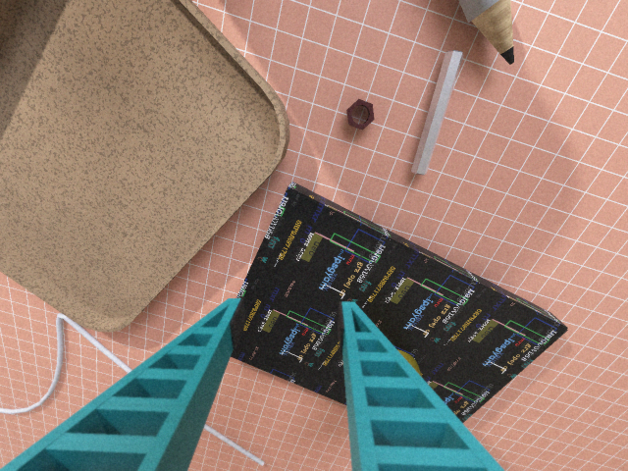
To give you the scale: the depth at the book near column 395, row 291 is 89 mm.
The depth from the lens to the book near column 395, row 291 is 89 mm.
